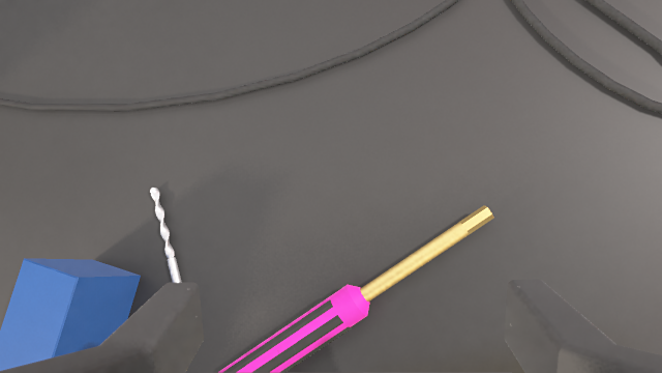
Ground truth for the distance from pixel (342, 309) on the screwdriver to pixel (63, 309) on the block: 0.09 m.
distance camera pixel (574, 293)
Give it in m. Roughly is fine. The depth is 0.15 m.
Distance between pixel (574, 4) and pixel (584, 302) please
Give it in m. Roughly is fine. Straight line: 0.1 m.
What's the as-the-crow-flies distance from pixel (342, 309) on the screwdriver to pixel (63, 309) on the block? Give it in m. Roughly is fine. I'll go with the given 0.09 m.
